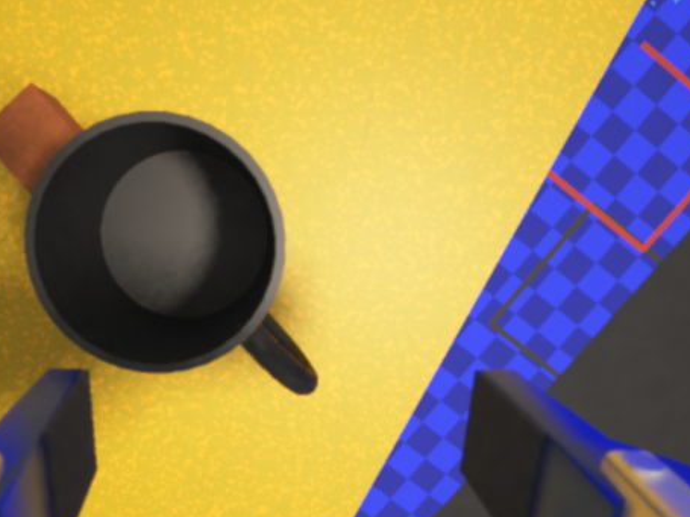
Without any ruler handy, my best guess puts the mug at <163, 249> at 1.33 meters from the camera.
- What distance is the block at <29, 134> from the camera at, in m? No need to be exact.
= 0.18
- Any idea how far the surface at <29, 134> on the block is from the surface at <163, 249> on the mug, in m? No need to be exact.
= 0.07
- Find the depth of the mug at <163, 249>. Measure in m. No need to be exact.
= 0.21
